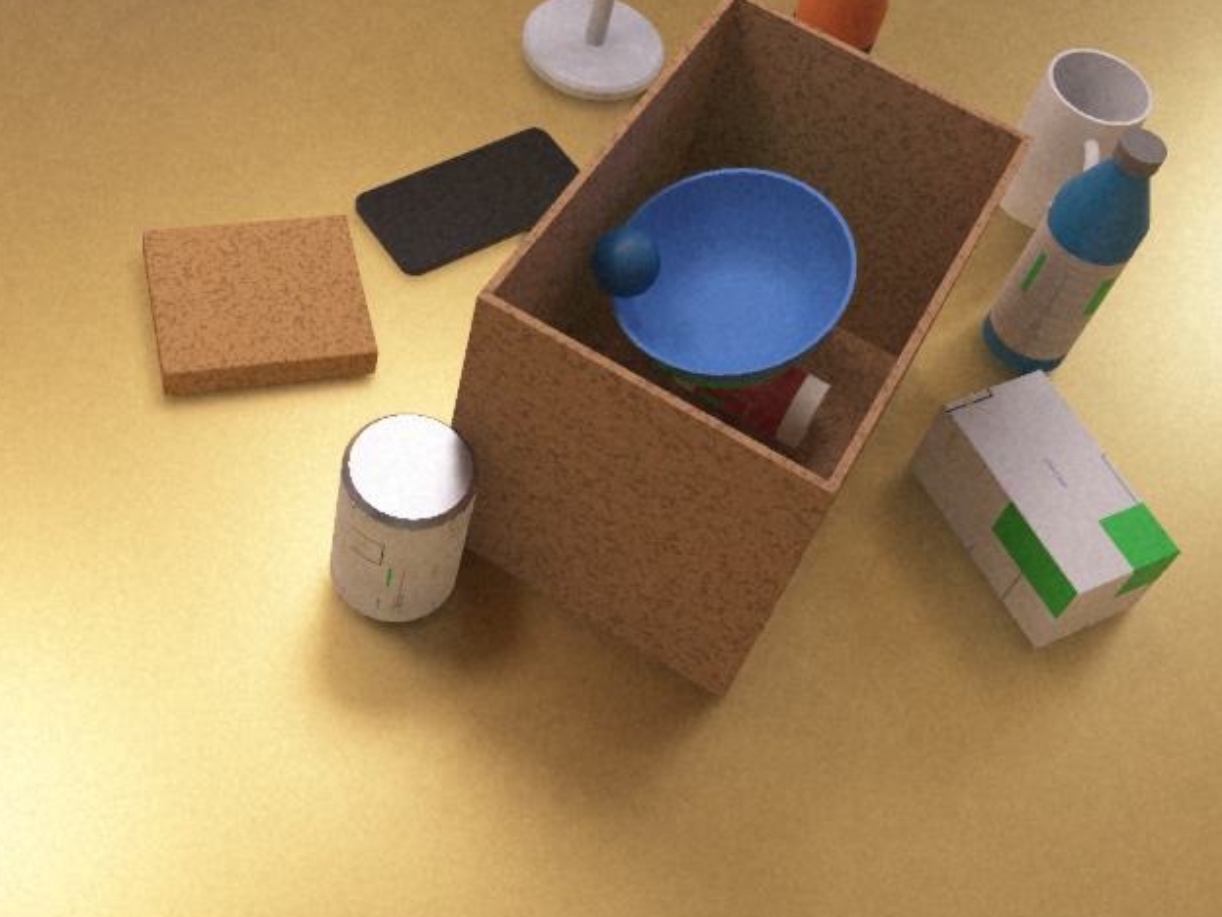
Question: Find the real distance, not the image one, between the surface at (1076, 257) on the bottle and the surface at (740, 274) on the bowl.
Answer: 23 cm.

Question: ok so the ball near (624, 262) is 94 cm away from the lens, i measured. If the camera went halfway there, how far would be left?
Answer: 47 cm.

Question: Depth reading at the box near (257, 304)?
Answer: 106.6 cm.

